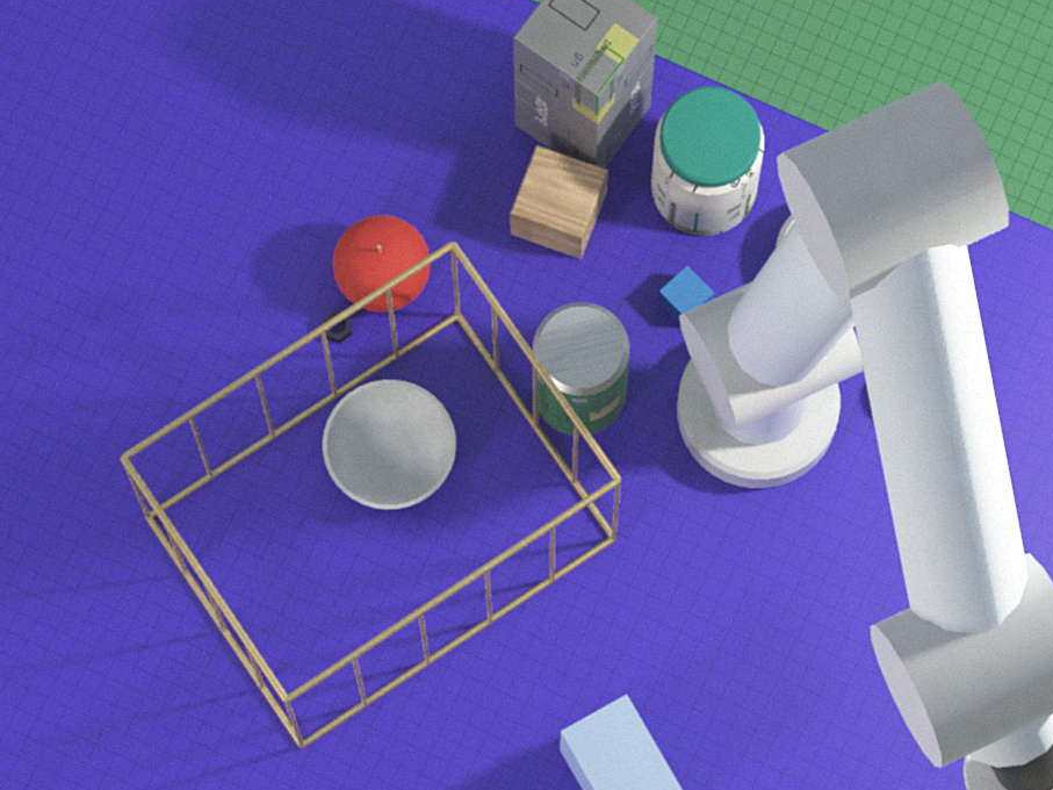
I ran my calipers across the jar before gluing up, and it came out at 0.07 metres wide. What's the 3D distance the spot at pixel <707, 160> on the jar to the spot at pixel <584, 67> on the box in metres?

0.11

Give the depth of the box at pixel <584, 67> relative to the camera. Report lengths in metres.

2.65

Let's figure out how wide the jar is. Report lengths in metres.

0.07

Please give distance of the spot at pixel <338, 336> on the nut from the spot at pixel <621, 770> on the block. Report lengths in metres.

0.37

